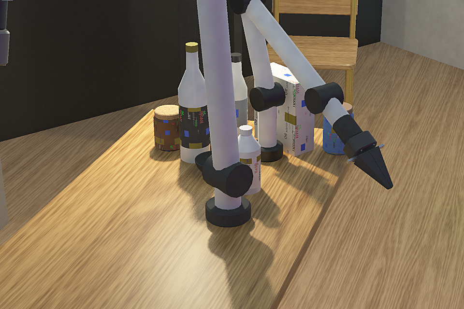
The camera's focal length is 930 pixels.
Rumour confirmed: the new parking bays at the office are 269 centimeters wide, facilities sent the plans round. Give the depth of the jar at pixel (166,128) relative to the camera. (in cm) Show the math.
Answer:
Real span ≈ 12.0 cm
Edge pixels: (165, 105), (167, 151)
Apparent span = √((167 - 165)² + (151 - 105)²) = 46 px
Distance from the camera = focal length · real span / apparent span = 930 · 12.0 / 46 = 242.6 cm
